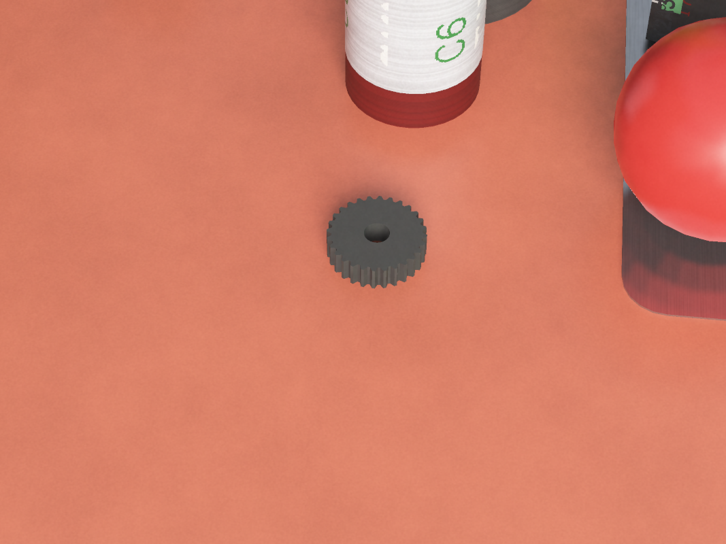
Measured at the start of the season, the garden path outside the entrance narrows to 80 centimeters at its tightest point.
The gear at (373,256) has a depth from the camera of 52 centimeters.
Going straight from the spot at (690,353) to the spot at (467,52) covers 12 centimeters.
